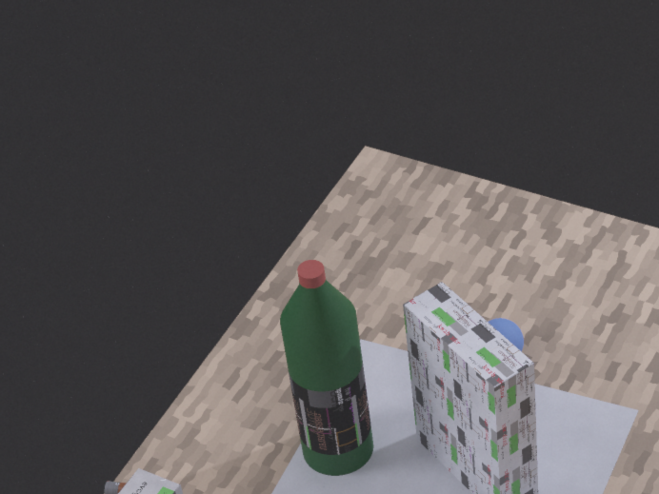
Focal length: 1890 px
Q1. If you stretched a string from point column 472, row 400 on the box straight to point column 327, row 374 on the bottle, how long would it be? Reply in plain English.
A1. 0.17 metres

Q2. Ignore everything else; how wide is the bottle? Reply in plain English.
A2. 0.09 metres

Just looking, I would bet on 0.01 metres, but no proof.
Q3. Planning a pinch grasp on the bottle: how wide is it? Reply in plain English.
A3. I'd estimate 0.09 metres.

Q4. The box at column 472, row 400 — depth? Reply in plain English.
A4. The camera is 2.13 metres from the box at column 472, row 400.

